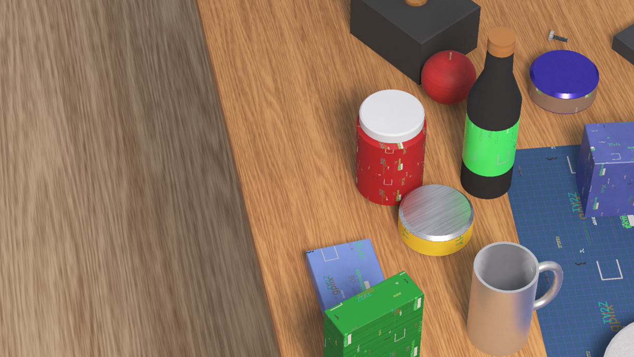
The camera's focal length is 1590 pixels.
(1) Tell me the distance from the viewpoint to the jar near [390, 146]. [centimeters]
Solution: 177 cm
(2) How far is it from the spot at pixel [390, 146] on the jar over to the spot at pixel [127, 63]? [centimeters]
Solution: 153 cm
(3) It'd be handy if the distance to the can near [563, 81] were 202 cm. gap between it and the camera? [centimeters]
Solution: 193 cm
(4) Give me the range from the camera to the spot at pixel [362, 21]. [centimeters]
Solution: 200 cm
